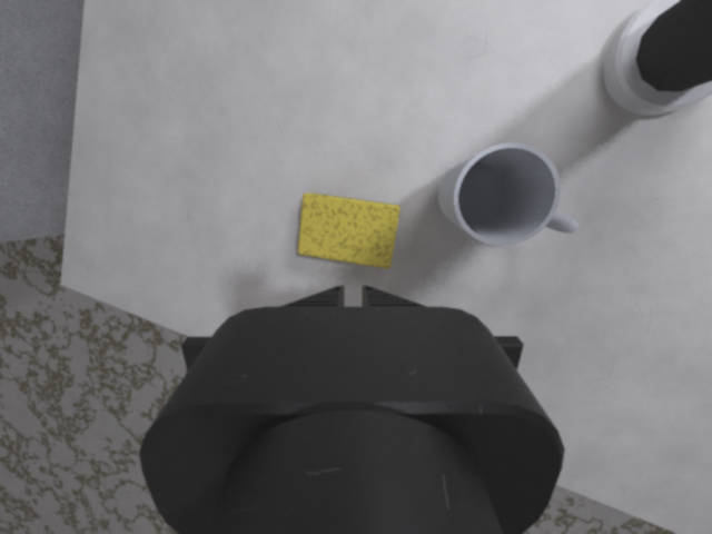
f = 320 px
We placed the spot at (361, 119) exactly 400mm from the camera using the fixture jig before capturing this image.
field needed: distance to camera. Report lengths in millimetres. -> 400mm.
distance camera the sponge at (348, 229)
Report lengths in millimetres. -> Roughly 402mm.
